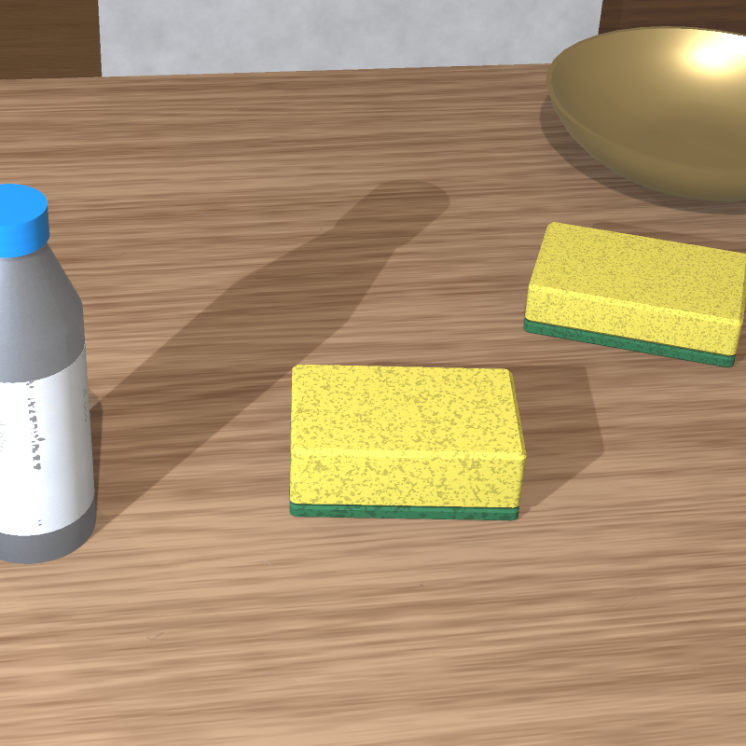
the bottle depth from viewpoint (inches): 23.5
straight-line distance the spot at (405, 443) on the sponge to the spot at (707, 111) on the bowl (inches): 16.4
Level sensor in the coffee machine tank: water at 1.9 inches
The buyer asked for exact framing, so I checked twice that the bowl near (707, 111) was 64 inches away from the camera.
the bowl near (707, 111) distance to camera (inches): 64
